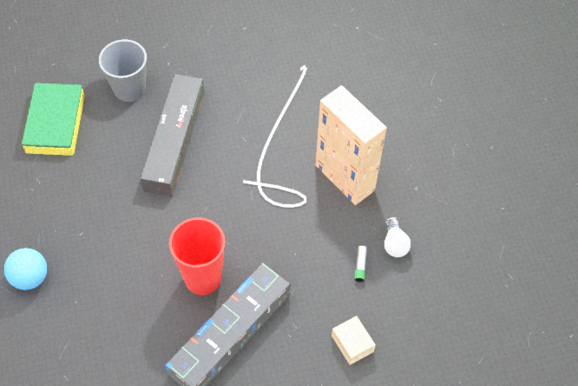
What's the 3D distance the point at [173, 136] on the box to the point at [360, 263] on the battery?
33 cm
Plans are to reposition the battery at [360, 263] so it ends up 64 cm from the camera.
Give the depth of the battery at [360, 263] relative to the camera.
129 cm
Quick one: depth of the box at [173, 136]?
136 cm
